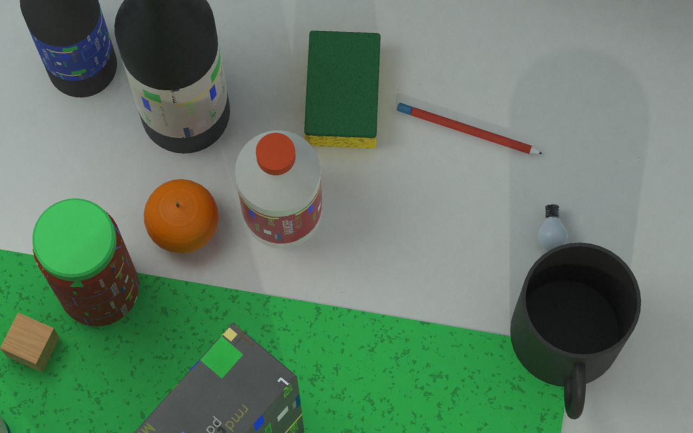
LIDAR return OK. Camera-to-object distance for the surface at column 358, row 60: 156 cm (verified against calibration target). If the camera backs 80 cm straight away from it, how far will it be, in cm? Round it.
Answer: 236 cm.
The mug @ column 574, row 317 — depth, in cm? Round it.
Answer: 152 cm.
